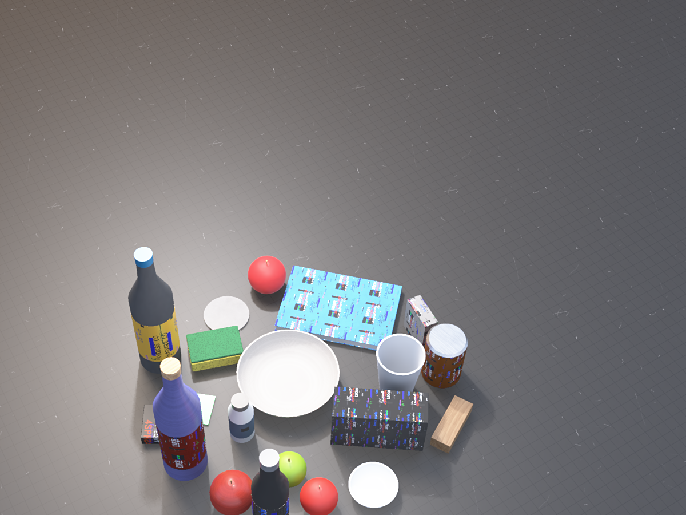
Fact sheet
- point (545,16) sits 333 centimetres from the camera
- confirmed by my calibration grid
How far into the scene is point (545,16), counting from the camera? It's 333 centimetres away.
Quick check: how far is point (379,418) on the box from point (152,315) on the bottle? I get 53 centimetres.
